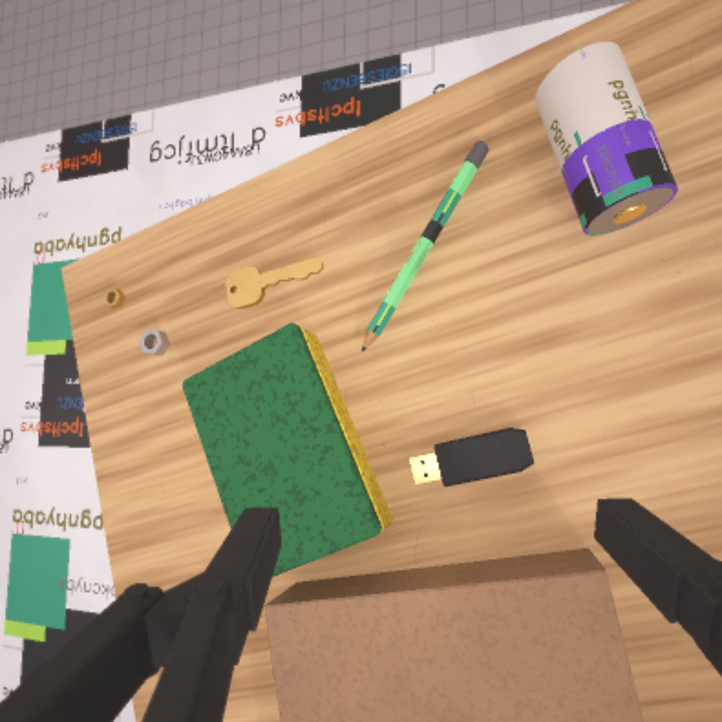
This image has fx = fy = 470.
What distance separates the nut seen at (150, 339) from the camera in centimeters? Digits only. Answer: 25.8
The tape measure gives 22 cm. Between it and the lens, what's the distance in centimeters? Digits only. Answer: 22
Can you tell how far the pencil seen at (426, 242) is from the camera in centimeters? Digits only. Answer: 18.6
